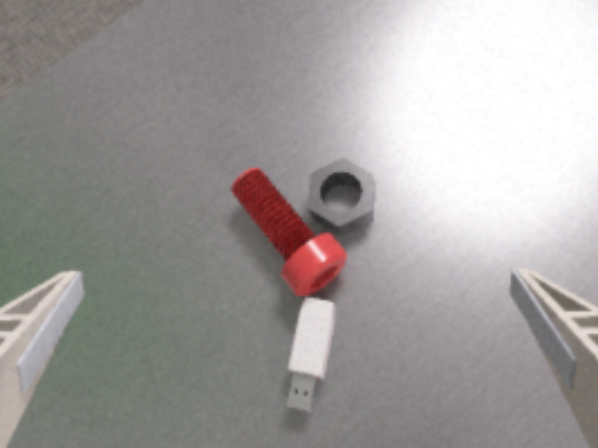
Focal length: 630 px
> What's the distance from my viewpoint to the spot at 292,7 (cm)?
29.8 cm
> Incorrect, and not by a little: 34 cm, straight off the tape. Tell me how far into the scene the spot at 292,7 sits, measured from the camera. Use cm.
34 cm
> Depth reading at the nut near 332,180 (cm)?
29.4 cm
